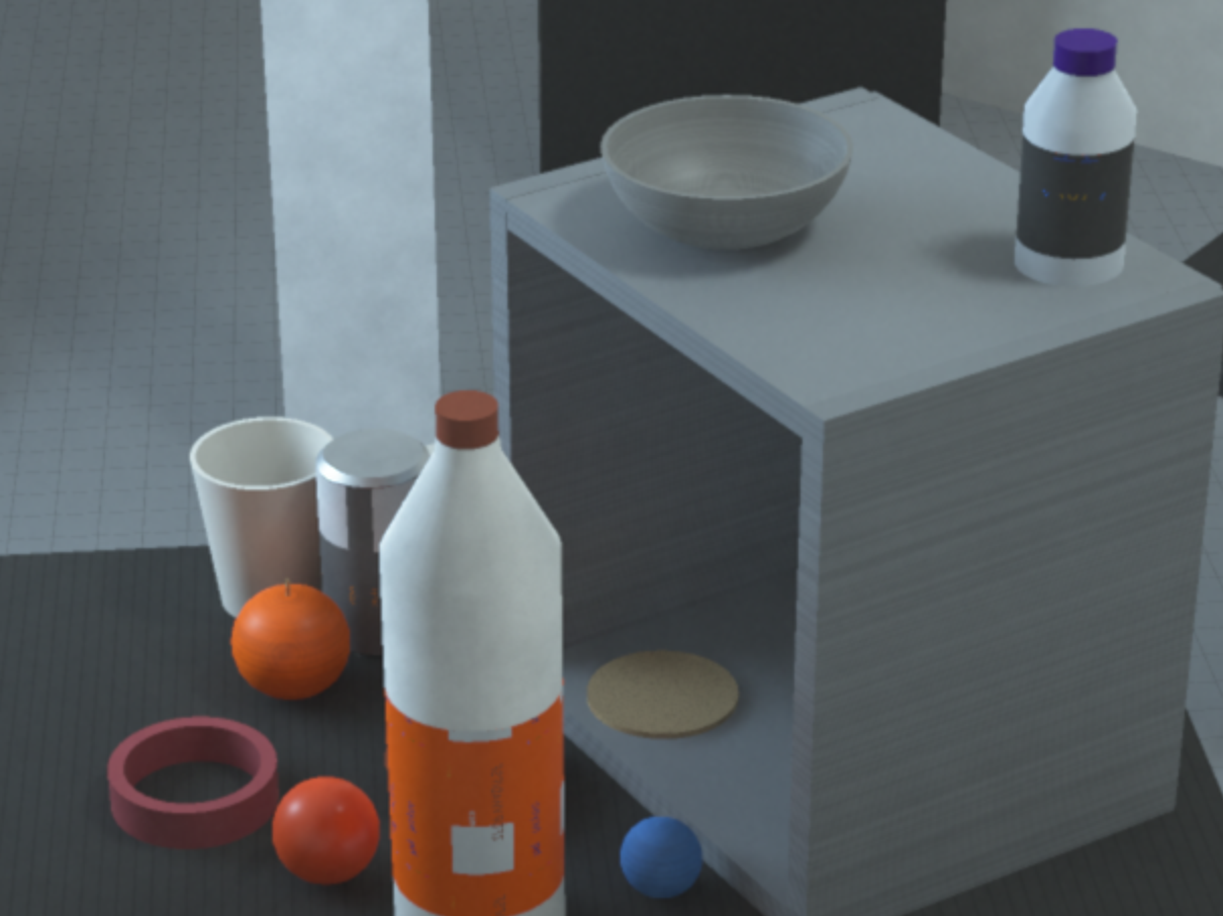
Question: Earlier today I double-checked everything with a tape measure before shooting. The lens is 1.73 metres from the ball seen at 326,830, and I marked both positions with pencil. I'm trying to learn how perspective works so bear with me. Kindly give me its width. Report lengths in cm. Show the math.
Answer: Depth = 173.0 cm (as stated)
Edges: (273, 830), (377, 830)
Span in pixels = 377 - 273 = 104 px
Focal length ~ 3390 px
Actual span = depth * span in pixels / focal length = 173.0 * 104 / 3390 = 5.3 cm
